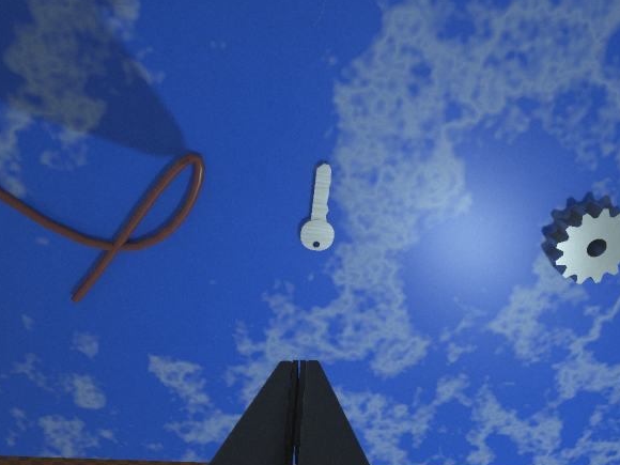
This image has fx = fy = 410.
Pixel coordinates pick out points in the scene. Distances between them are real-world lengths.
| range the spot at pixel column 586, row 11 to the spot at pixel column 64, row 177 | 269 millimetres. |
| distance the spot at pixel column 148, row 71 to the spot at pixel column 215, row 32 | 37 millimetres. |
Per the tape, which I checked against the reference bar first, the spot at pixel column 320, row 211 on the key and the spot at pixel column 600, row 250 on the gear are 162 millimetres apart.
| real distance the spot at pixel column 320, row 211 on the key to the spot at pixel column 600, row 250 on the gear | 162 millimetres. |
